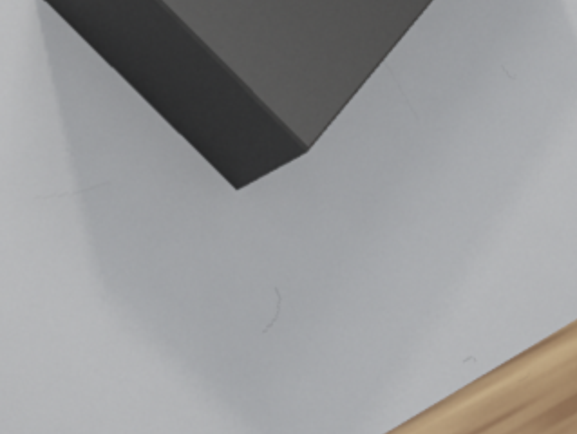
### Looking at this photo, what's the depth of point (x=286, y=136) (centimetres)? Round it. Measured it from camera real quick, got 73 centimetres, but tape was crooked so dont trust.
19 centimetres

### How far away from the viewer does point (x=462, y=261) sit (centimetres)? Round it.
25 centimetres

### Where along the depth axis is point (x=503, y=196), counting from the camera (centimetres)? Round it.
26 centimetres

